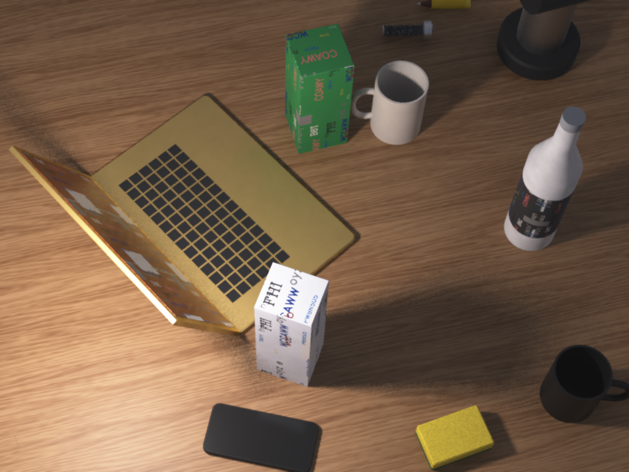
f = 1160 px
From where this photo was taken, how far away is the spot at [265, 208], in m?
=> Close to 1.74 metres.
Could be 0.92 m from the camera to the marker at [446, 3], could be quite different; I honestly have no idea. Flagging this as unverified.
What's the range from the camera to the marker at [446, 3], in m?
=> 1.93 metres.
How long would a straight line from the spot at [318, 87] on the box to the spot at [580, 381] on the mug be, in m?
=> approx 0.56 metres
